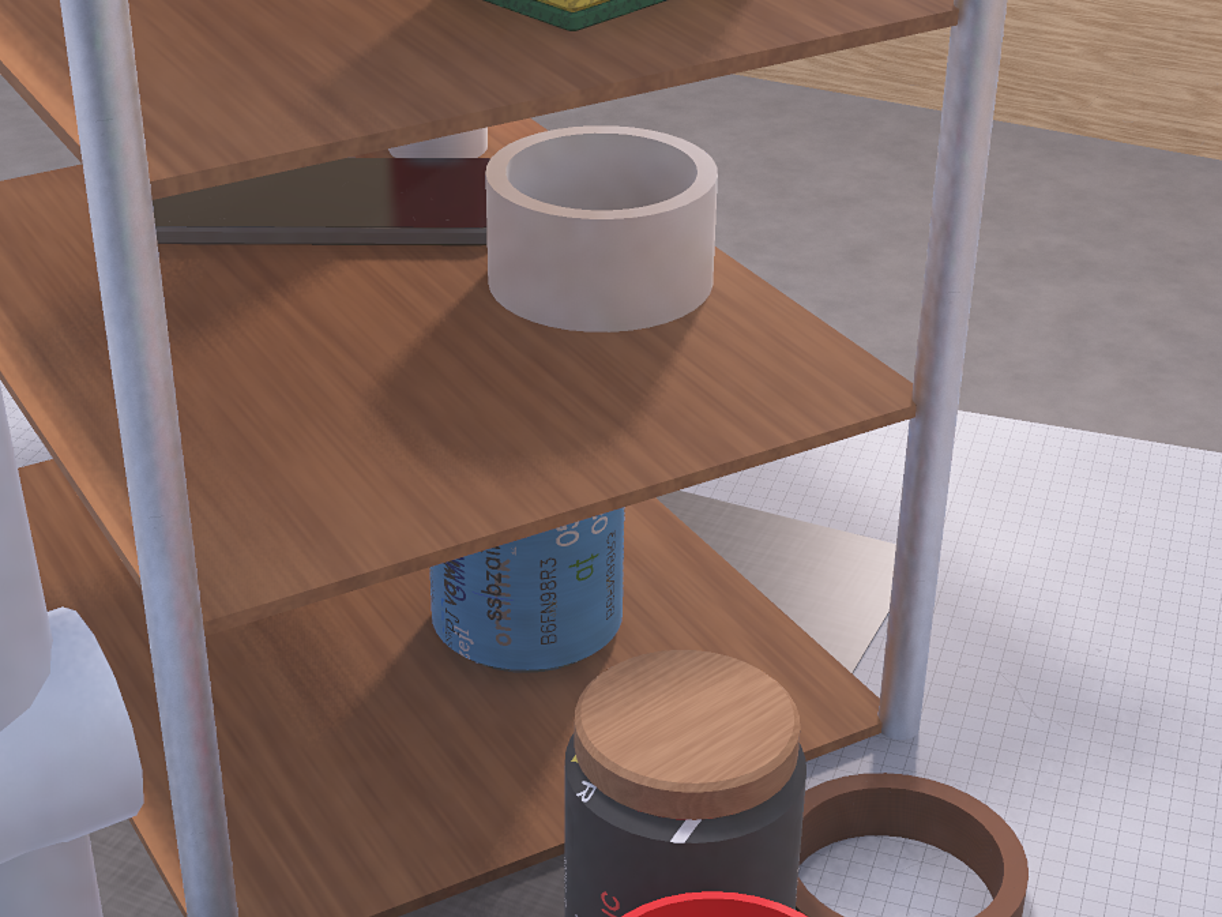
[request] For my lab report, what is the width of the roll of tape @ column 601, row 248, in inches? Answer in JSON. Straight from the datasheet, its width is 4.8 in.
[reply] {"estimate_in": 4.8}
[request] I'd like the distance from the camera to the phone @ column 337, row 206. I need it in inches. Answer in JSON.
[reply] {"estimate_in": 47.3}
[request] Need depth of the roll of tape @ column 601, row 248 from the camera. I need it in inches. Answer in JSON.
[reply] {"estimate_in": 41.9}
